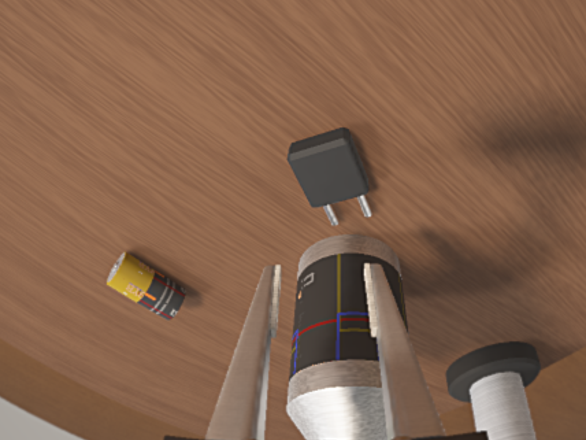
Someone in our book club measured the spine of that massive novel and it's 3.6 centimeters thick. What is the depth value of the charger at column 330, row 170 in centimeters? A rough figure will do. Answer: 20
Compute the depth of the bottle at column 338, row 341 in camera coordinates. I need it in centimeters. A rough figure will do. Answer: 20
